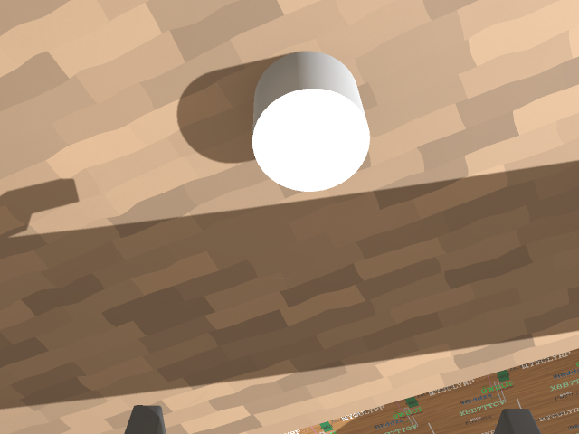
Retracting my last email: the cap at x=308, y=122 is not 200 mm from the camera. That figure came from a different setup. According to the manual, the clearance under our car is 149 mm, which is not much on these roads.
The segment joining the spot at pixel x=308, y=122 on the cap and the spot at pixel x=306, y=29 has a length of 34 mm.
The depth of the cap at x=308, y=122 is 182 mm.
